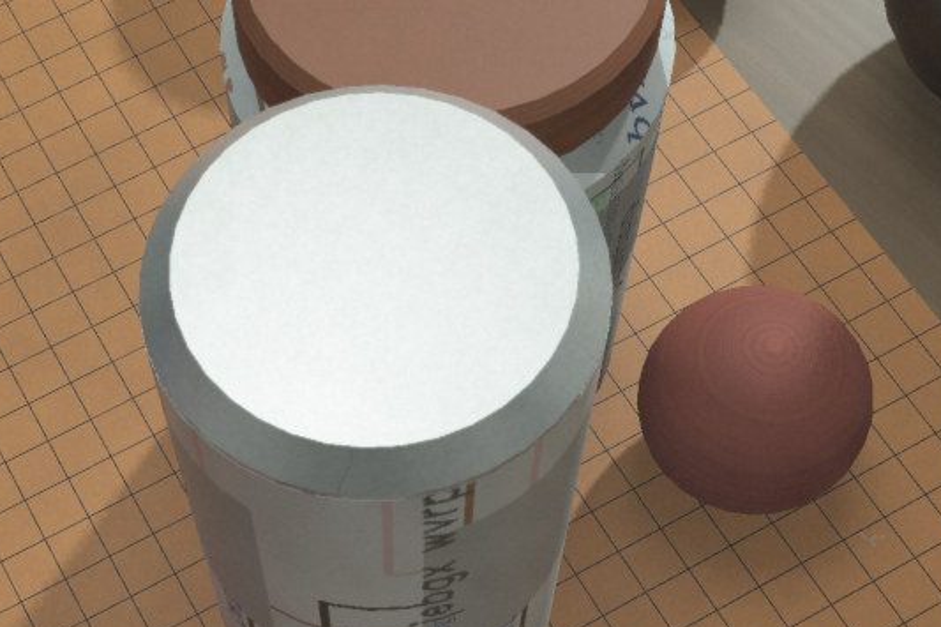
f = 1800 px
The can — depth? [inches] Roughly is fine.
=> 7in
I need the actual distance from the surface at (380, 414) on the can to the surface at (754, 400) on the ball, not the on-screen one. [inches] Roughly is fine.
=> 5in
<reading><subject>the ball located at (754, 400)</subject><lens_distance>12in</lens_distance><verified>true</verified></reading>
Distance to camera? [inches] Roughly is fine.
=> 12in
